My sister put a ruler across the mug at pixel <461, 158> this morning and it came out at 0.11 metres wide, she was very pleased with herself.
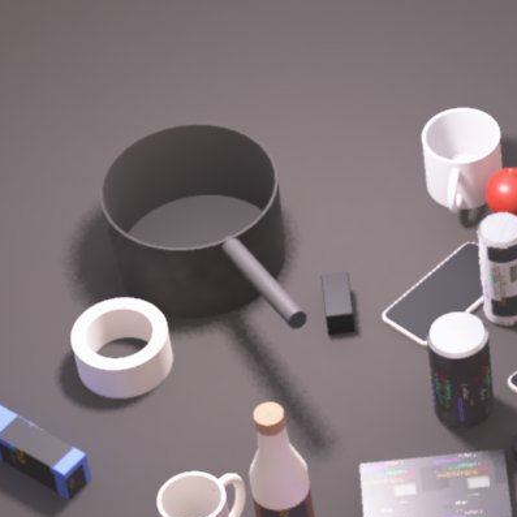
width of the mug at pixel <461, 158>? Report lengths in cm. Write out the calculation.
Actual span ≈ 11.0 cm (given)
No estimate is needed, so the answer is 11.0 cm.
